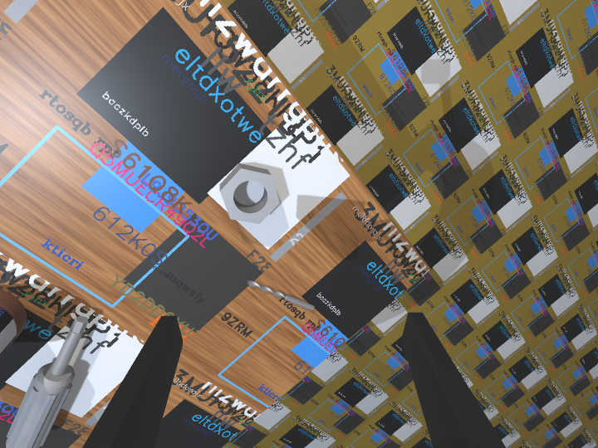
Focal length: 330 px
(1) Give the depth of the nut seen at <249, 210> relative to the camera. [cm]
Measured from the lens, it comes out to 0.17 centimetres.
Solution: It looks closer to 25.3 centimetres, so I'd double-check that 0.17 centimetres.
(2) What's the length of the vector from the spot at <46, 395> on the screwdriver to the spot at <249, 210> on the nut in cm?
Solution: 21.1 centimetres
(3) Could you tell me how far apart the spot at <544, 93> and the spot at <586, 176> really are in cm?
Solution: 38.7 centimetres
